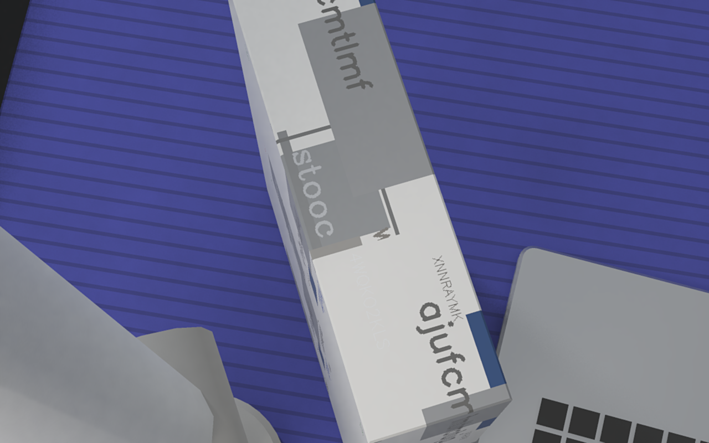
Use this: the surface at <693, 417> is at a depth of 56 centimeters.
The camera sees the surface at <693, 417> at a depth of 56 centimeters.
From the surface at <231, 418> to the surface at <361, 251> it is 8.9 centimeters.
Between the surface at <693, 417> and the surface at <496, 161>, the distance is 15.9 centimeters.
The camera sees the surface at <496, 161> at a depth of 60.8 centimeters.
